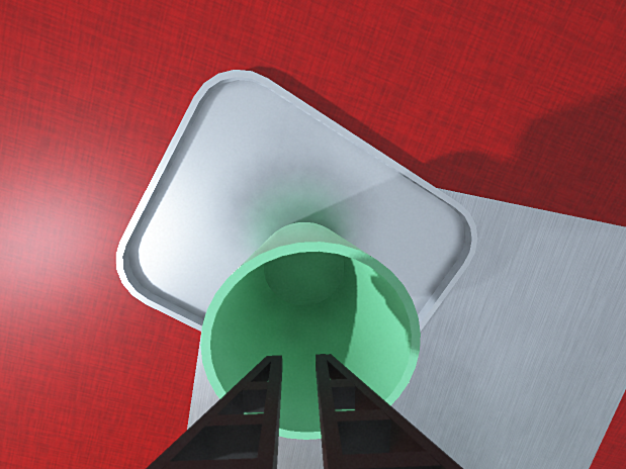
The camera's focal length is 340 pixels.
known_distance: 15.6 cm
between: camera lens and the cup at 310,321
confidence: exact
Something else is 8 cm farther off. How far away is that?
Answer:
23.6 cm.
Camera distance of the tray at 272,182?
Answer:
15.7 cm.
